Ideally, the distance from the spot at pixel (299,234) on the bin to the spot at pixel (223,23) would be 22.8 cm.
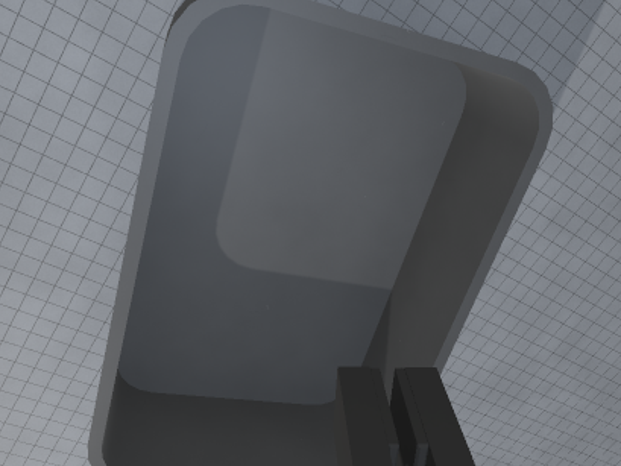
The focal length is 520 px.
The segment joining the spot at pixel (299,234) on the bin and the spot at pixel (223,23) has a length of 11.6 cm.
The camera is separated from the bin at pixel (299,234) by 28.3 cm.
